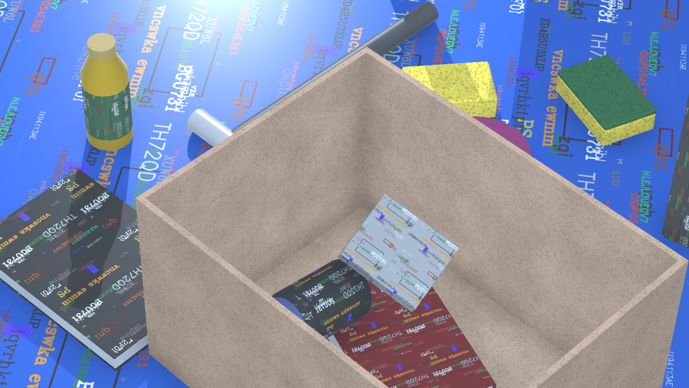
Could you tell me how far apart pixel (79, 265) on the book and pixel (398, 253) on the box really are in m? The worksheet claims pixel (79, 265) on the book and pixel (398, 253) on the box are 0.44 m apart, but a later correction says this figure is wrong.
0.34 m
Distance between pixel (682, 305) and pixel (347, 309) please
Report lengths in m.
0.36 m
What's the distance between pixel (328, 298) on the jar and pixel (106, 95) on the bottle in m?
0.38 m
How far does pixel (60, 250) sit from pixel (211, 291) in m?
0.3 m
